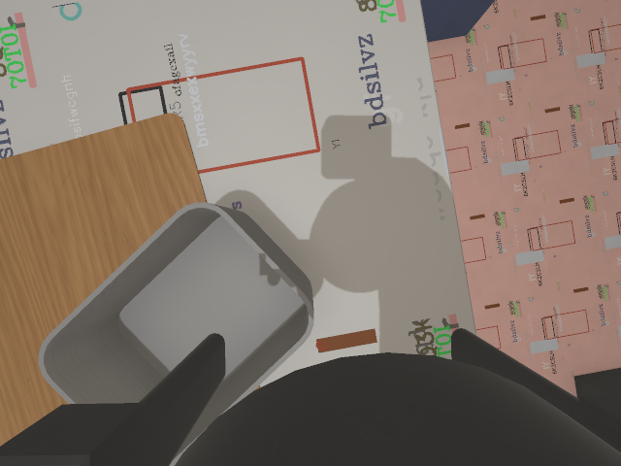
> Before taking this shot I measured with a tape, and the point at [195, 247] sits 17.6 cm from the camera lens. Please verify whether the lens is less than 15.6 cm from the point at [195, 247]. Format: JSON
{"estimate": false}
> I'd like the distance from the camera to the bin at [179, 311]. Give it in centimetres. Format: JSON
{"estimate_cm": 17.7}
